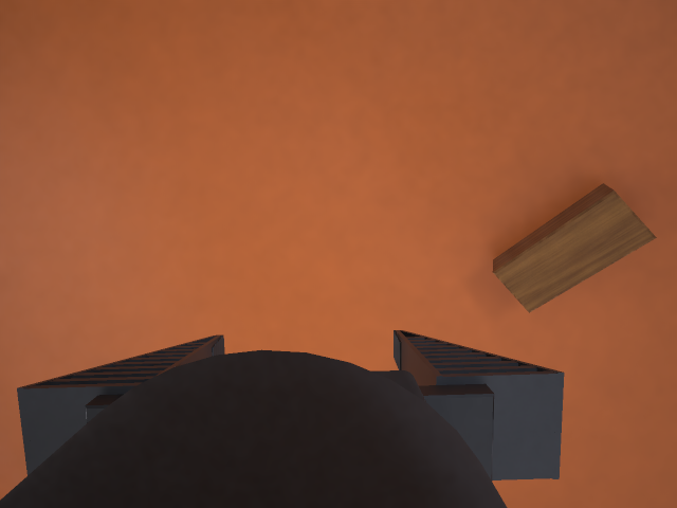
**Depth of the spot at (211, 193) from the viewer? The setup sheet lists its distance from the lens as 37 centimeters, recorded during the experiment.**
37 centimeters

